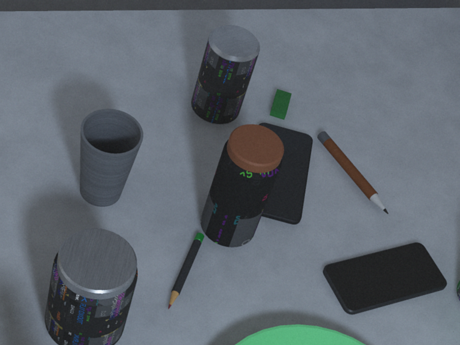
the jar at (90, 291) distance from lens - 102.8 centimetres
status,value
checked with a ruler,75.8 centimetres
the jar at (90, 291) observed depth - 75.8 centimetres
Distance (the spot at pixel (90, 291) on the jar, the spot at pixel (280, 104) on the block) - 36 centimetres
